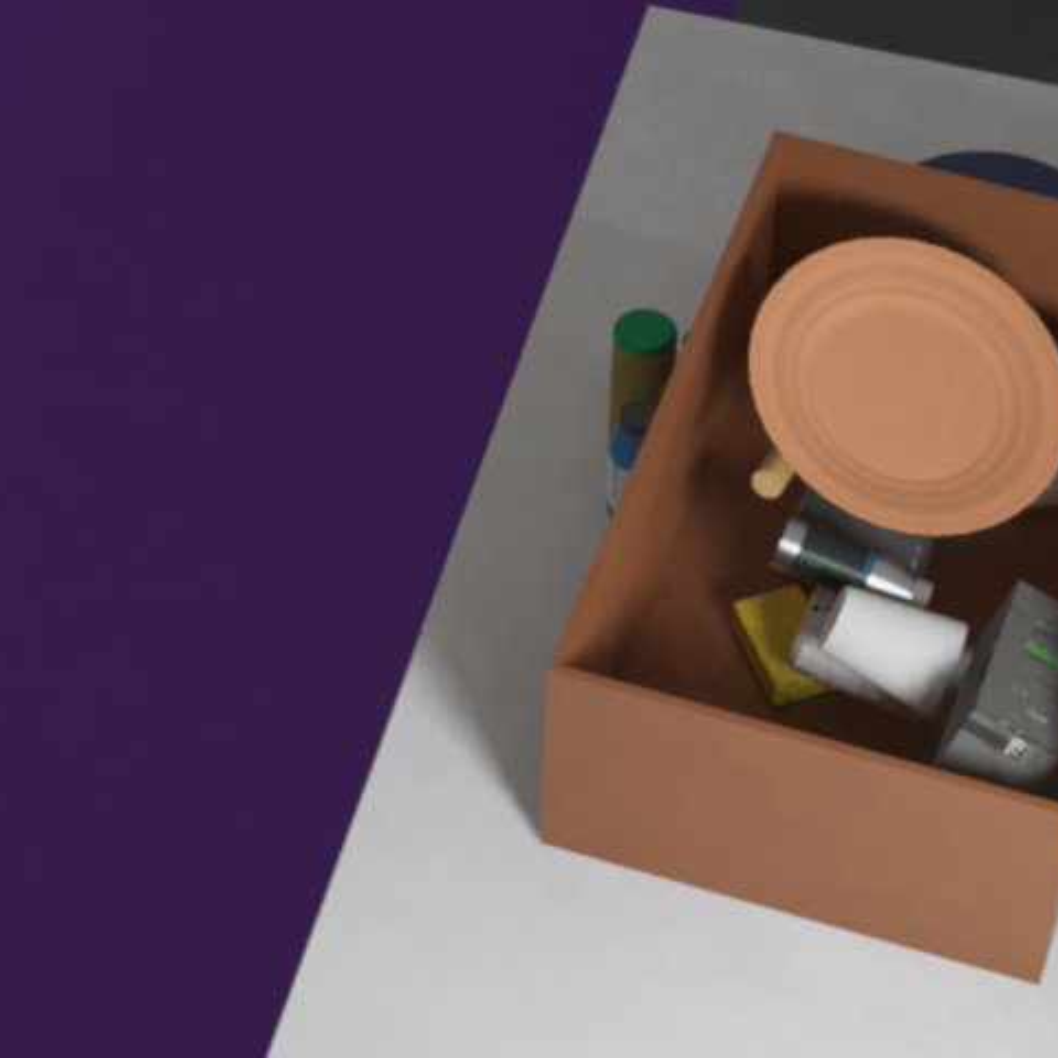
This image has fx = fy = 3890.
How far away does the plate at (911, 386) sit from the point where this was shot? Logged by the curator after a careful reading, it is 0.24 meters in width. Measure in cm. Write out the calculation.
Real span ~ 24.0 cm (your figure)
Edges: (783, 280), (1038, 493)
Span in pixels = sqrt((1038 - 783)**2 + (493 - 280)**2) = 332 px
Distance = focal length * real span / span in pixels = 3890 * 24.0 / 332 = 281.2 cm
